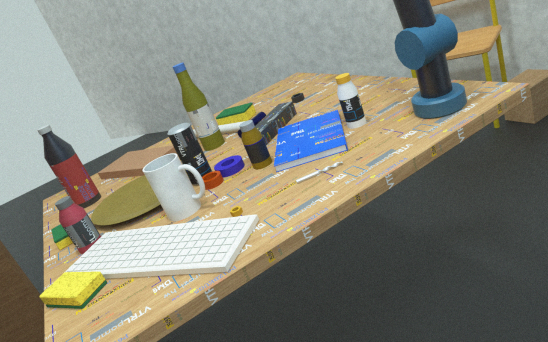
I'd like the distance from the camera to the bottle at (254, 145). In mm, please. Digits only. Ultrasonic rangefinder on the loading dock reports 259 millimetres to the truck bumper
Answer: 930
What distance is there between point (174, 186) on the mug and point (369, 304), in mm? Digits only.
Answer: 1076
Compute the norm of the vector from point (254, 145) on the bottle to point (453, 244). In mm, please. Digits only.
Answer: 1180
